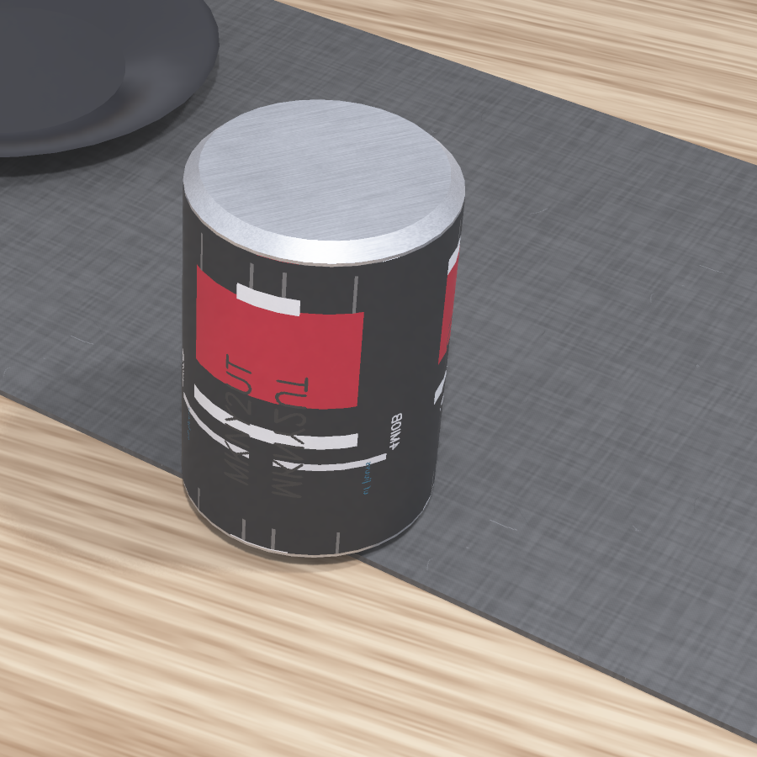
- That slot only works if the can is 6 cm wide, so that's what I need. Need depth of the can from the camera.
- around 53 cm
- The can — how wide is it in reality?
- around 7 cm
